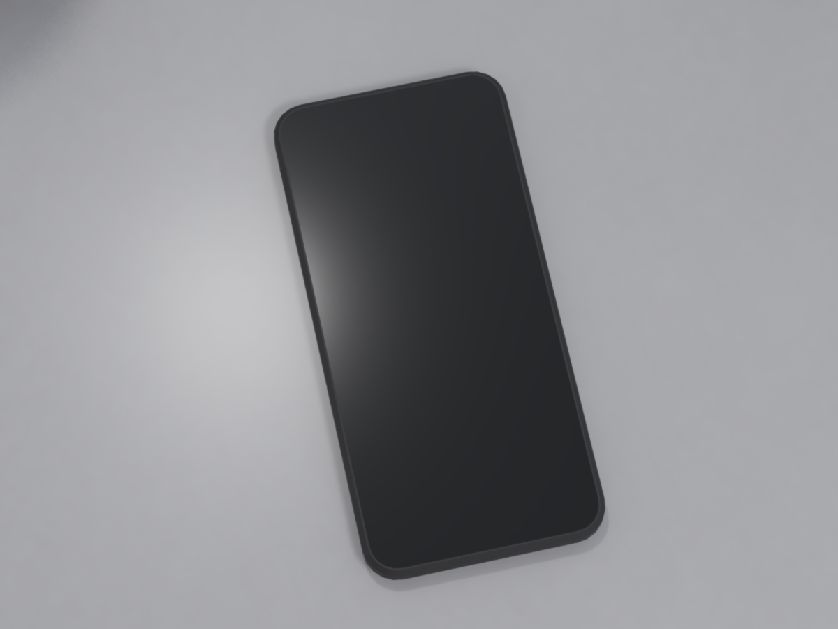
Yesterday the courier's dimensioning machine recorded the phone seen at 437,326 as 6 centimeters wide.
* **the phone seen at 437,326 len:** 12 centimeters
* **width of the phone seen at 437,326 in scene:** 6 centimeters
